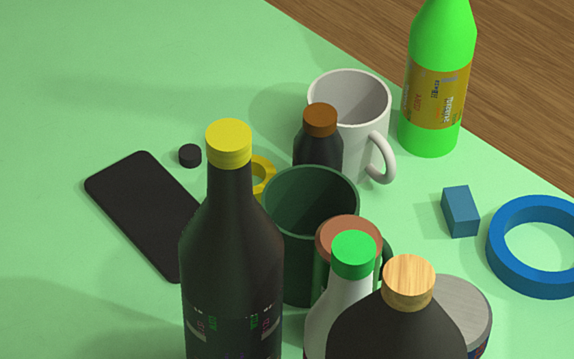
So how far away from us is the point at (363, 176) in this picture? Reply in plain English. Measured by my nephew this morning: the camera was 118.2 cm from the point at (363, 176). 118.2 cm.
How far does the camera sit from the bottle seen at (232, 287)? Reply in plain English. That's 85.9 cm.
